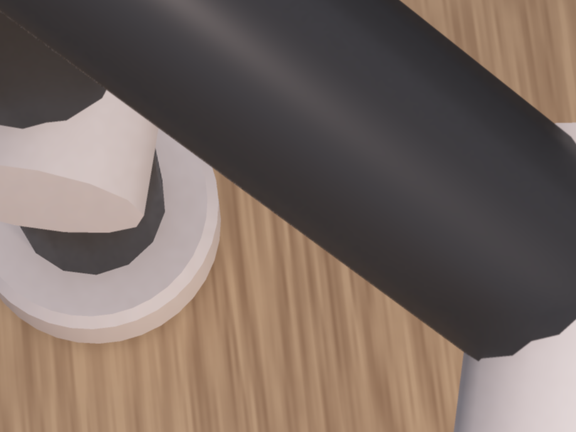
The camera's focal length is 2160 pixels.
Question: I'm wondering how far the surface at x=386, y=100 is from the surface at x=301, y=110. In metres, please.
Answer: 0.02 m.

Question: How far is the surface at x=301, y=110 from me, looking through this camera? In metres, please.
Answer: 0.46 m.

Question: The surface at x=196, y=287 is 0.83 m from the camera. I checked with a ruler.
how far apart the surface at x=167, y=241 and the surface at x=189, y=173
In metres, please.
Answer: 0.03 m.

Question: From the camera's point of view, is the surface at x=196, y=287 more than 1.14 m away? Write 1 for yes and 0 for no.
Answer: 0

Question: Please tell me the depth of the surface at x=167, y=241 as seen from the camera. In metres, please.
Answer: 0.81 m.

